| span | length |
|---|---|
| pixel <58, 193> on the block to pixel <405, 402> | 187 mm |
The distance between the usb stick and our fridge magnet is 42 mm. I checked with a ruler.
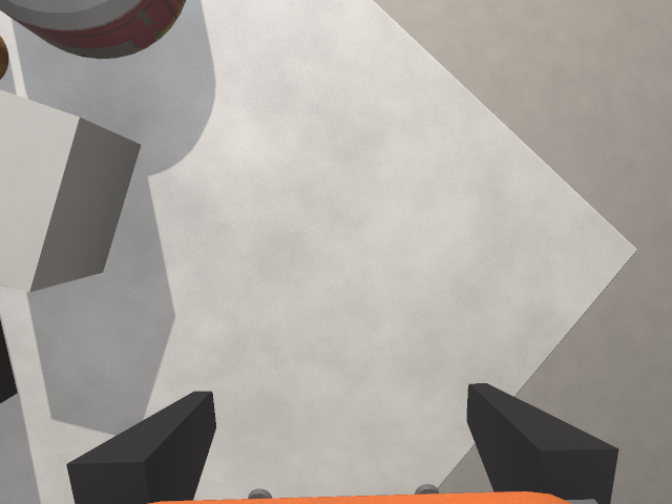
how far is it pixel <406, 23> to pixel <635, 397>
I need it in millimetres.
1186
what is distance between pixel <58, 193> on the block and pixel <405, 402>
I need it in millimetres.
187
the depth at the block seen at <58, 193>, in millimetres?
133
